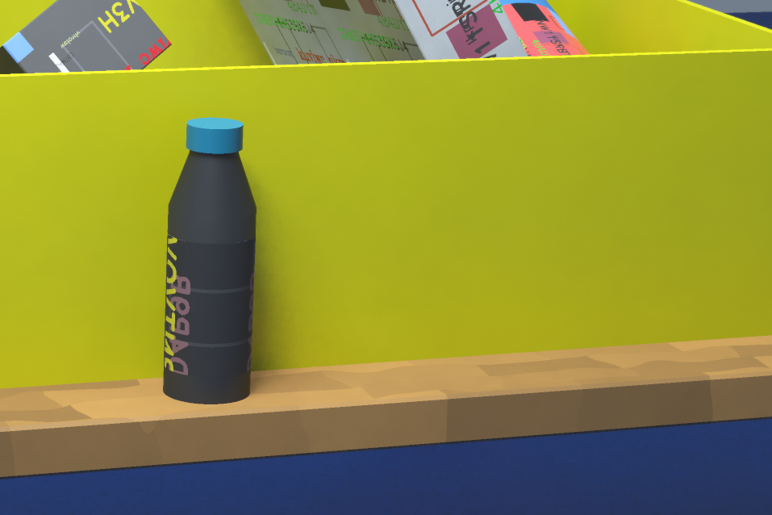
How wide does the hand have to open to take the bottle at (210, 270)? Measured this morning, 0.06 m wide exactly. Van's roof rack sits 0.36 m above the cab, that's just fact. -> 0.06 m
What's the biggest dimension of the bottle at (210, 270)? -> 0.2 m
